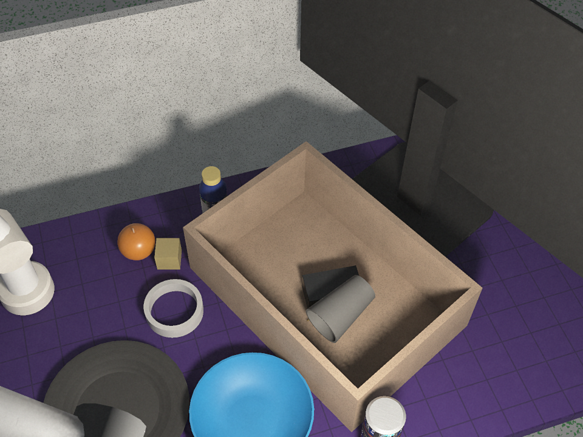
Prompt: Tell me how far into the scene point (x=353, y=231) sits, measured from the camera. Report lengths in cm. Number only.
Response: 136.8

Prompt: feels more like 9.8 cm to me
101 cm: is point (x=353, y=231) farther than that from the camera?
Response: Yep

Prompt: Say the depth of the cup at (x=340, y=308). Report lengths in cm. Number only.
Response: 120

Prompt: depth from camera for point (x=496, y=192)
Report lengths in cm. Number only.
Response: 123.5

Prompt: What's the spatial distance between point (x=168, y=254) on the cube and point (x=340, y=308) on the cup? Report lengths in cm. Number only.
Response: 30.4

